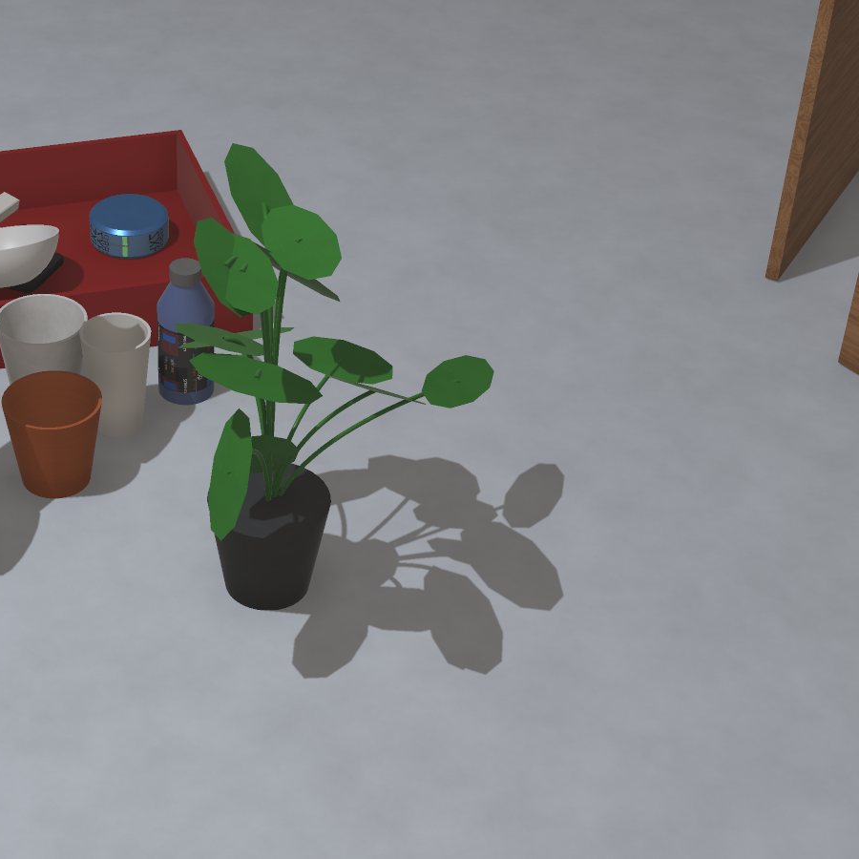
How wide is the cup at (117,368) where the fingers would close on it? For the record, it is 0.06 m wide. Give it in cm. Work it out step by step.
True size ≈ 6.0 cm (as stated)
So the width is 6.0 cm.
